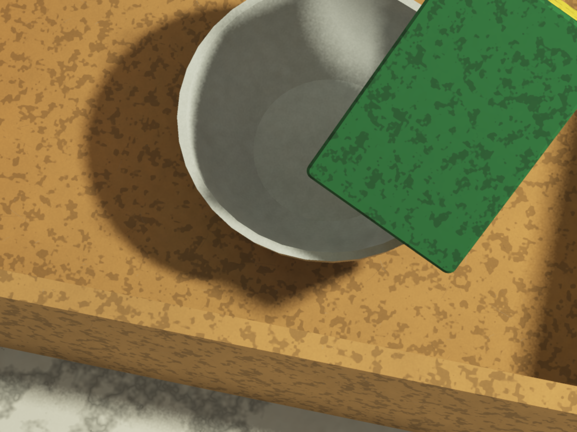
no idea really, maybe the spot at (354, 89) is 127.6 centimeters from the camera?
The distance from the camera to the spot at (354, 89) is 59.2 centimeters.
